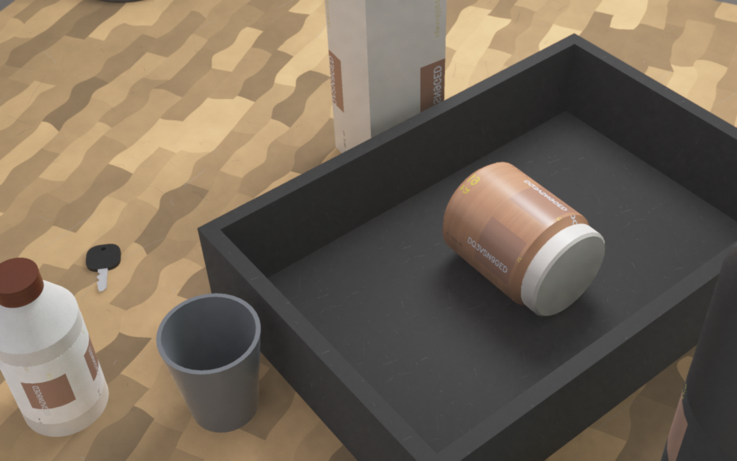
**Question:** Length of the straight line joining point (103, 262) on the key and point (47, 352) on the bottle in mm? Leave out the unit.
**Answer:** 176

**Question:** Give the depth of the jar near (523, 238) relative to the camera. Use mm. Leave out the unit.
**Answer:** 685

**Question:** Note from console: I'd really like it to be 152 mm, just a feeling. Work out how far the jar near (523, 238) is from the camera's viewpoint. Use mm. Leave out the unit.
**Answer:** 685

